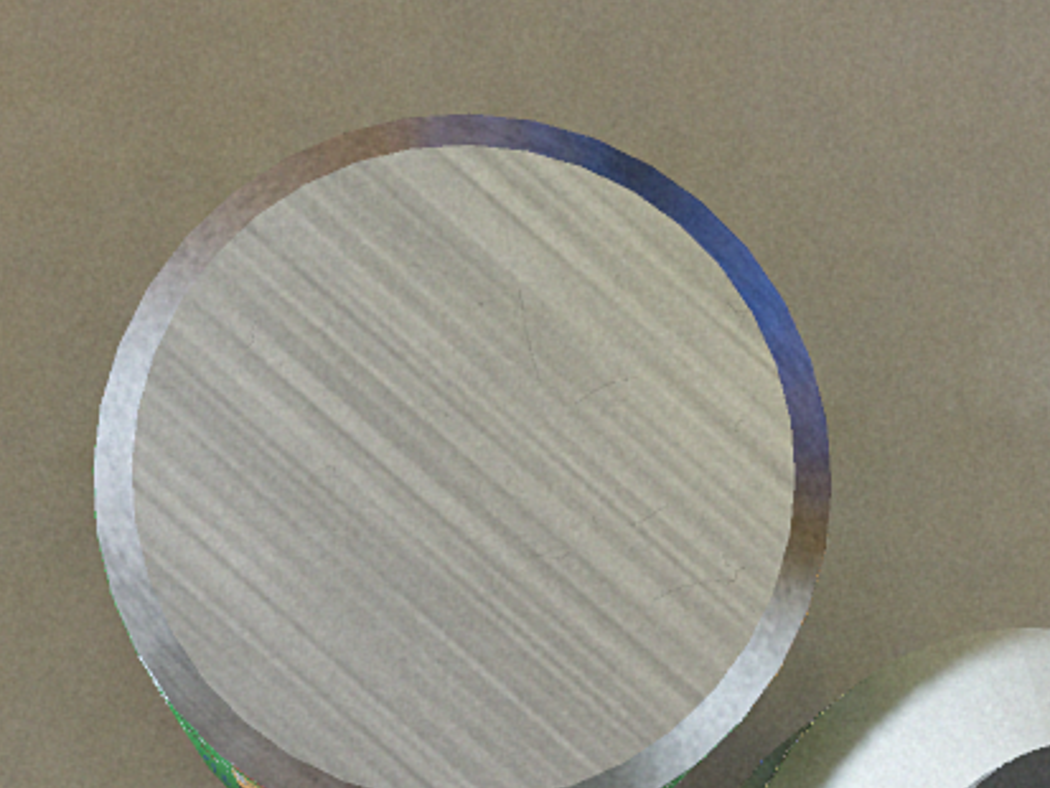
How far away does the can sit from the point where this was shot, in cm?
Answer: 46.8 centimetres
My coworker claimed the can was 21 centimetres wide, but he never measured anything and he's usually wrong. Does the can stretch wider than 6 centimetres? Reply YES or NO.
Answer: YES
